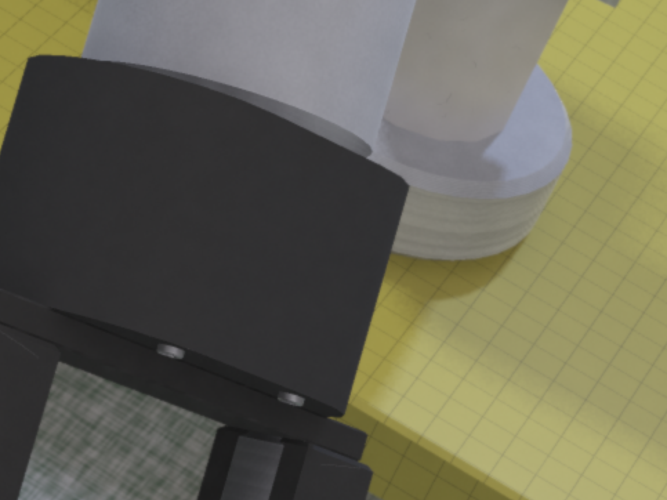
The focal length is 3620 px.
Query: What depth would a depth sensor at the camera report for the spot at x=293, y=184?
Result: Roughly 65.9 centimetres
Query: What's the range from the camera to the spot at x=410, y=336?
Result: Roughly 116.3 centimetres
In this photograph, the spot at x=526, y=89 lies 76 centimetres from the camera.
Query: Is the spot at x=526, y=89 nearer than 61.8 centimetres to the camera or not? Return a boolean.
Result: False
